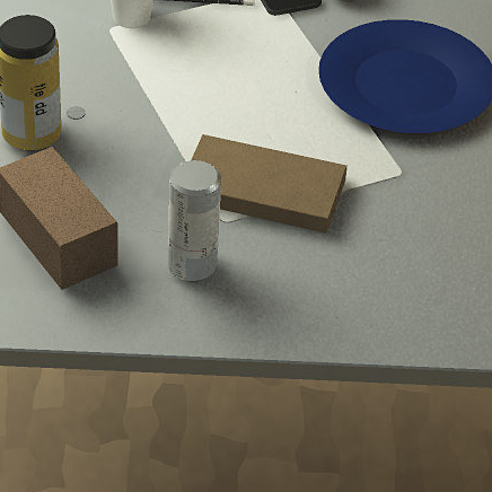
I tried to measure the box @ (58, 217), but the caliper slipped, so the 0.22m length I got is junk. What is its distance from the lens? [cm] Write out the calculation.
Physical size ≈ 15.5 cm
Endpoints: (14, 161), (101, 271)
Size in pixels = √((101 − 14)² + (271 − 161)²) = 140 px
Focal length ≈ 1780 px
Distance from the camera = focal length × physical size ÷ size in pixels = 1780 × 15.5 ÷ 140 = 197.1 cm
